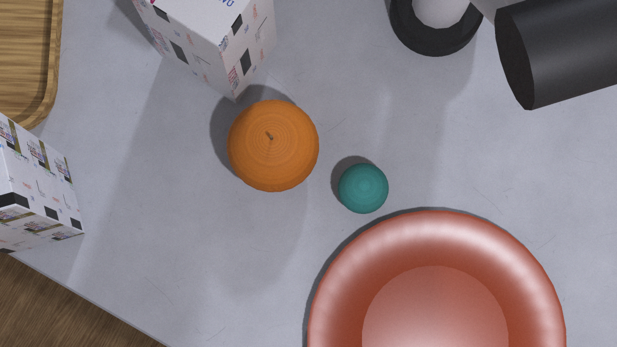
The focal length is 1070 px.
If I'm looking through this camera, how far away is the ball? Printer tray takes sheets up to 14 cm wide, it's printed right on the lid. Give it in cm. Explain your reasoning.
Actual span ≈ 4.2 cm
Edges: (340, 177), (385, 199)
Apparent span = √((385 - 340)² + (199 - 177)²) = 50 px
Depth = focal length · actual span / apparent span = 1070 · 4.2 / 50 = 89.9 cm
